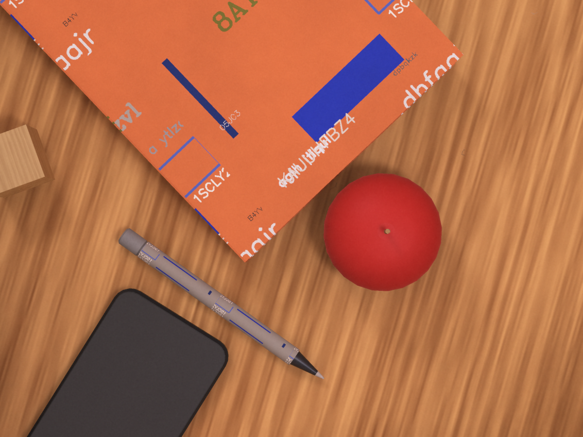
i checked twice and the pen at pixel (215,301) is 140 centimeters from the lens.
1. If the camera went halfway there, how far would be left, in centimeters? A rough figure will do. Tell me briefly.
That would be 70 centimeters.
